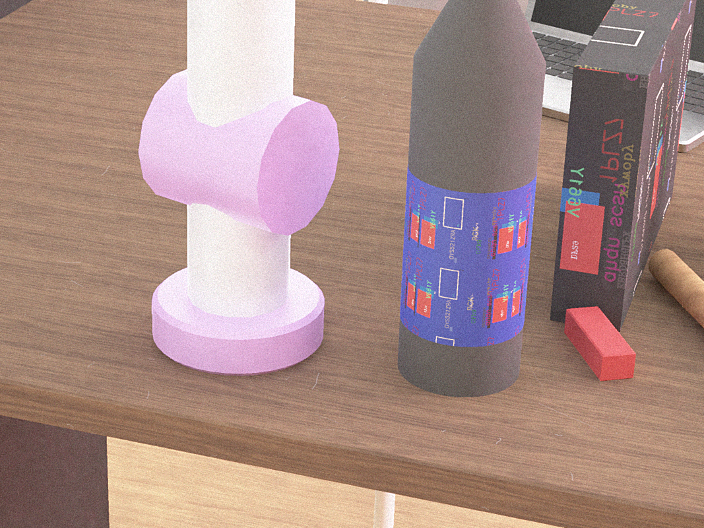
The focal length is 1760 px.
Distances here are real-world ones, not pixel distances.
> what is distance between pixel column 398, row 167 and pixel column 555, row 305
31.9 cm.
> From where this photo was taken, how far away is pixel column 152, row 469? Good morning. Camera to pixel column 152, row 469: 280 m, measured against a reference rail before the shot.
Roughly 278.8 cm. The 280 m figure must have the wrong number or unit.
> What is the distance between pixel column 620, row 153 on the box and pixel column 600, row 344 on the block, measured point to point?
13.8 cm.
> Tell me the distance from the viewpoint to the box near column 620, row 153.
126.8 cm.
